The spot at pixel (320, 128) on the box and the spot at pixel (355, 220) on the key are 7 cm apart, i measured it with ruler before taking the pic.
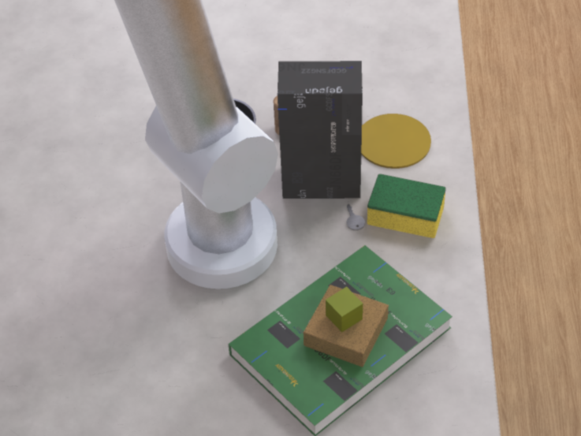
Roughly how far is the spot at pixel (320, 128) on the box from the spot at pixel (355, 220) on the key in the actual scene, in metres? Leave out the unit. 0.07
